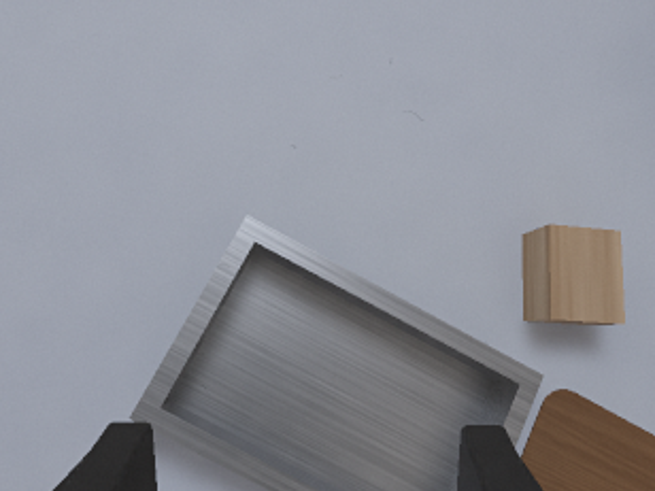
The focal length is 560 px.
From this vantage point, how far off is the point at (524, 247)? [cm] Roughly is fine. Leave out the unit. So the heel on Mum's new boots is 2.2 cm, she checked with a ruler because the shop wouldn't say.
24
